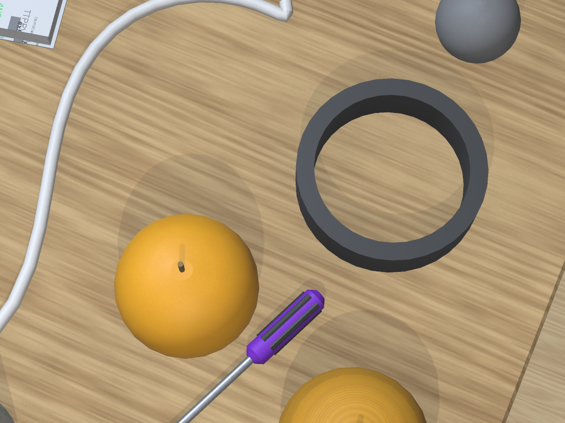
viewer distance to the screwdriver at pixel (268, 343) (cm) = 61.3
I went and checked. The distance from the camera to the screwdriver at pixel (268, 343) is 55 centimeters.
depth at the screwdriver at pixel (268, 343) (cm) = 55
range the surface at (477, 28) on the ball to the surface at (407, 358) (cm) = 14.8
